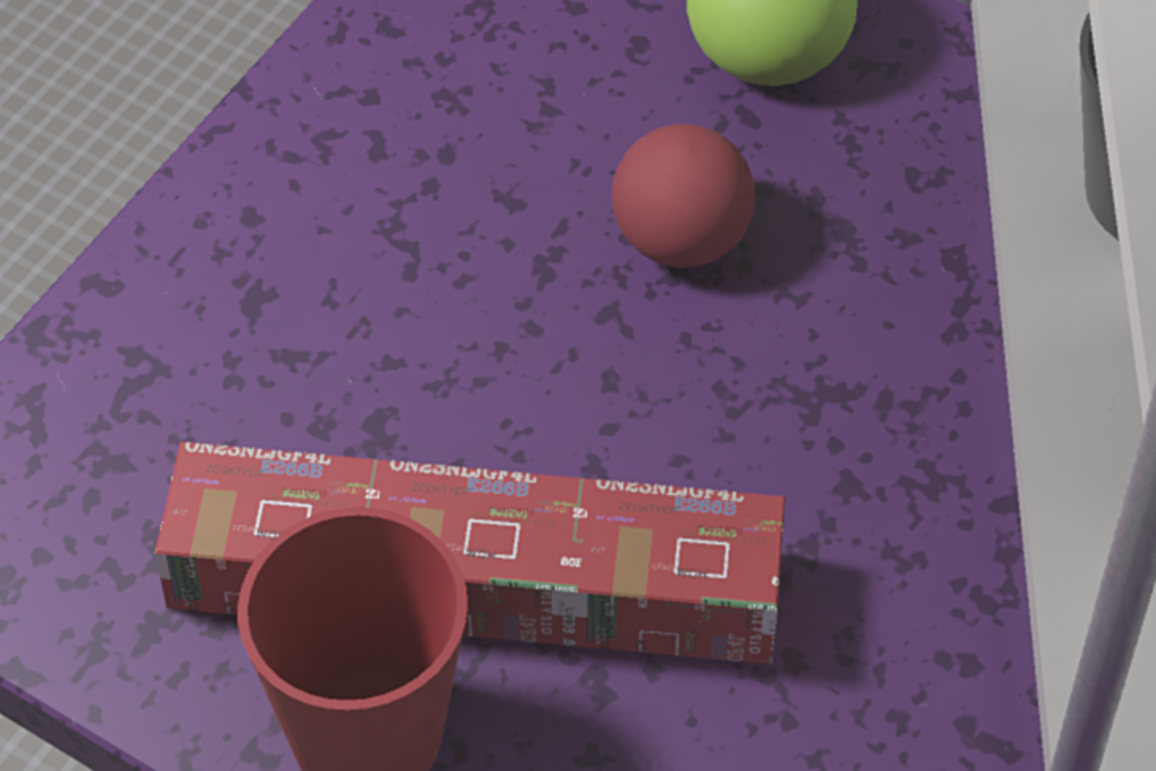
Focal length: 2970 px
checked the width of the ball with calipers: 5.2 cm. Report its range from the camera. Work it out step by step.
True span: about 5.2 cm (your figure)
Endpoints: (612, 195), (754, 195)
Span in the image = 754 - 612 = 142 px
Depth = focal length * true span / span in the image = 2970 * 5.2 / 142 = 108.8 cm
